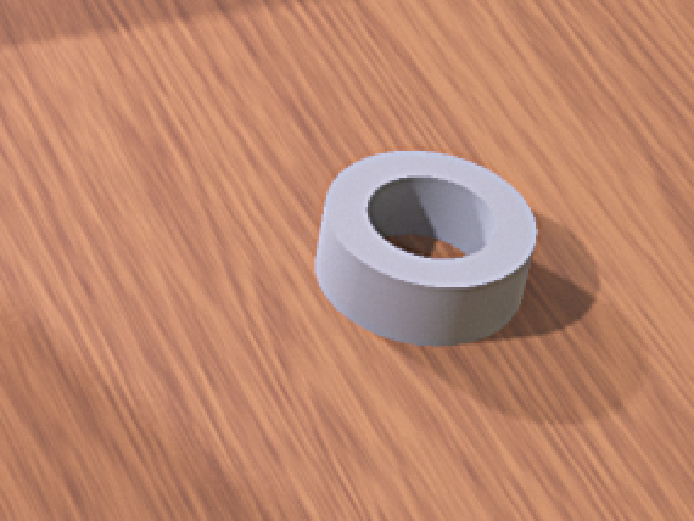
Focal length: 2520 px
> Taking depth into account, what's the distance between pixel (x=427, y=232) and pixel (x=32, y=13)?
Approximately 13.3 cm.
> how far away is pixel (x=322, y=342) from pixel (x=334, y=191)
Approximately 4 cm.
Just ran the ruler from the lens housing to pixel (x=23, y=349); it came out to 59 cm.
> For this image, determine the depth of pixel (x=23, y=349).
59 cm.
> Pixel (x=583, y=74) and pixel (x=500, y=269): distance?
Approximately 11.8 cm.
